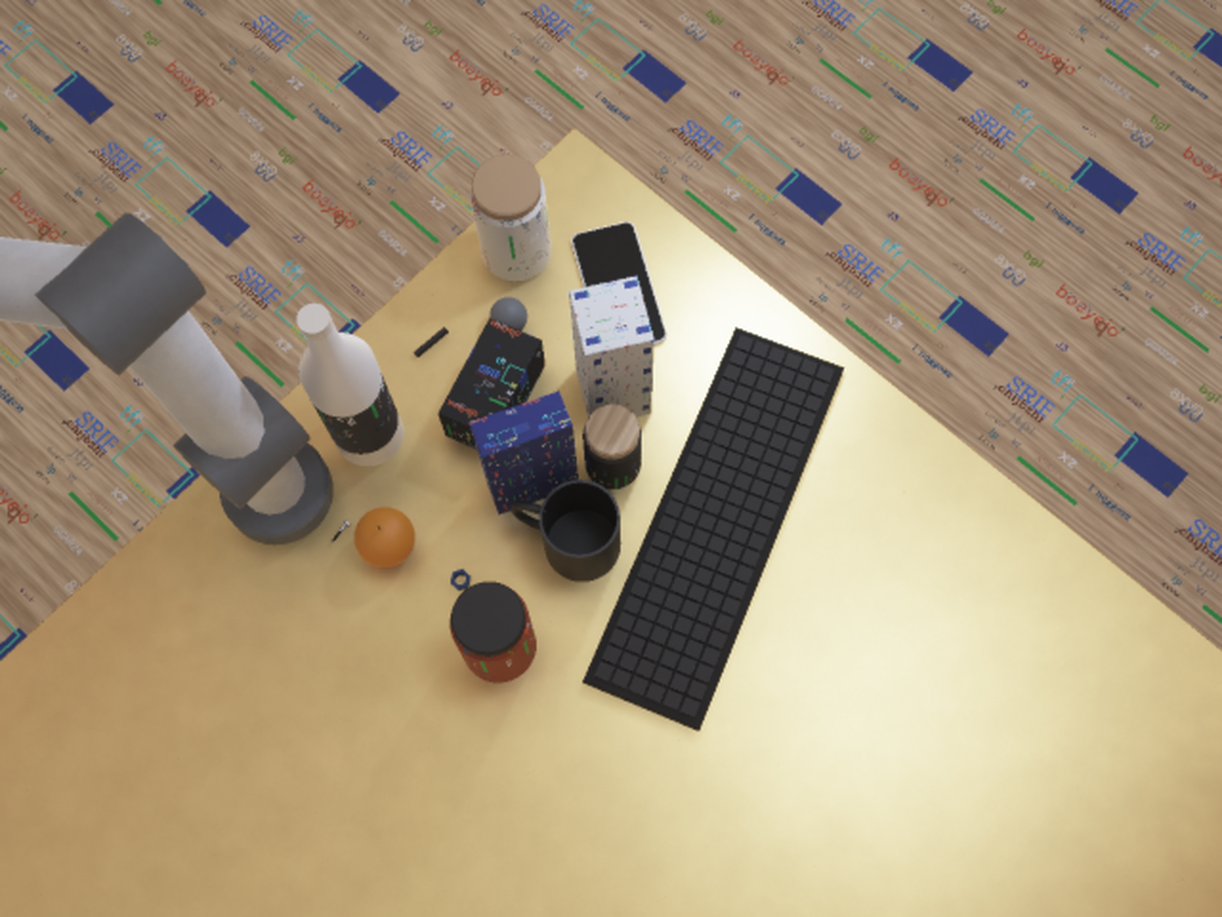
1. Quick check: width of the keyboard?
About 13 cm across.
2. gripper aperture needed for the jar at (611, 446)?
It's about 6 cm across.
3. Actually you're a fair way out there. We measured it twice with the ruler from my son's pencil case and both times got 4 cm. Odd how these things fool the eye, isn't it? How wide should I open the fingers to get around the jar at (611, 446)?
4 cm
